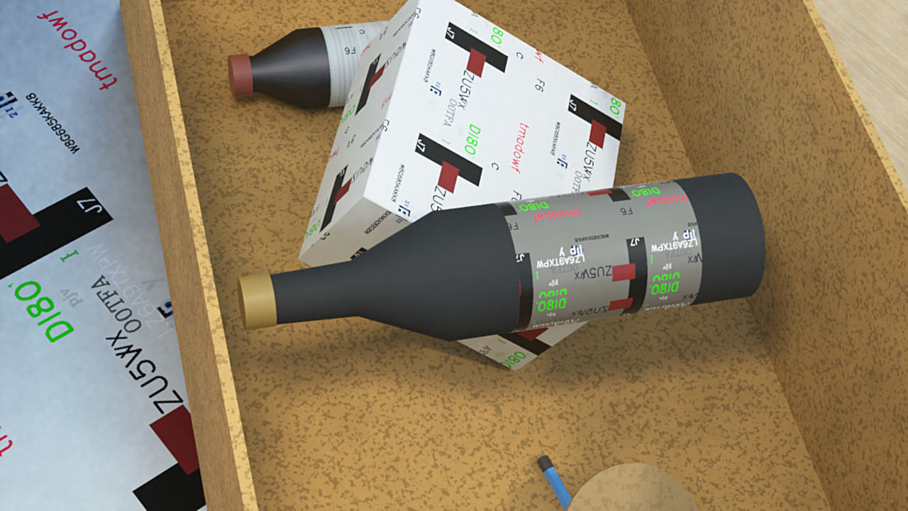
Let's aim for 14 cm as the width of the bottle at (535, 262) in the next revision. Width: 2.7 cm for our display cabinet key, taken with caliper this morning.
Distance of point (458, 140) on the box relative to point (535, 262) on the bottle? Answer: 13.6 cm
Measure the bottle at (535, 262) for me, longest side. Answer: 30.4 cm
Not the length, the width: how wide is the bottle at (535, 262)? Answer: 7.5 cm
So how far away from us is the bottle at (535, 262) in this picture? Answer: 86 cm
